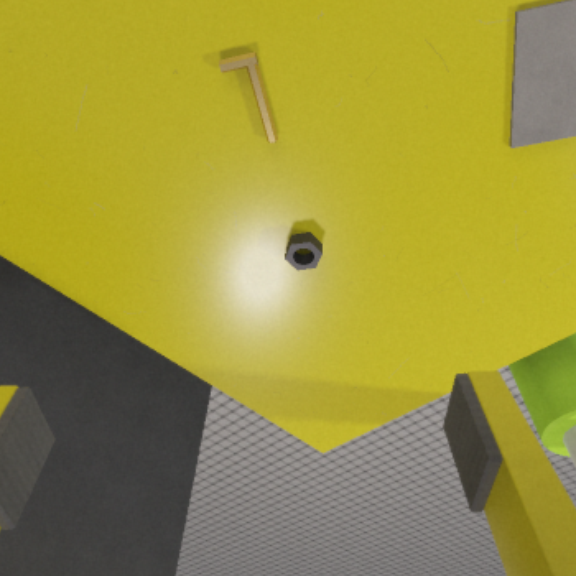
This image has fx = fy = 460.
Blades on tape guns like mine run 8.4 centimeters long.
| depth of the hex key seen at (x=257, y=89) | 28 centimeters |
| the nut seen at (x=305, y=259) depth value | 37 centimeters |
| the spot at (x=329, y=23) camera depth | 26 centimeters |
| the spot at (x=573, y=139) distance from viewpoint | 30 centimeters |
